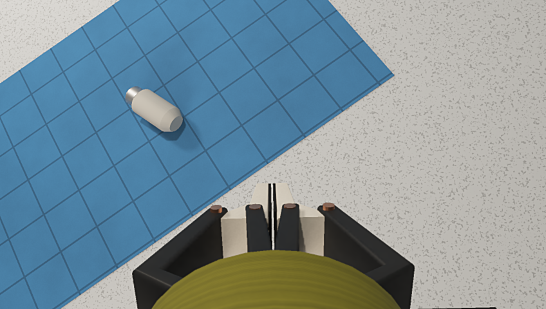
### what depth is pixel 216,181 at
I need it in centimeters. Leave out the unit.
27.6

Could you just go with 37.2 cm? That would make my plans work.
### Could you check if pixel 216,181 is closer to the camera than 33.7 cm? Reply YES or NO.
YES

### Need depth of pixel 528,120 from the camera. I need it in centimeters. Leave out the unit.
25.2

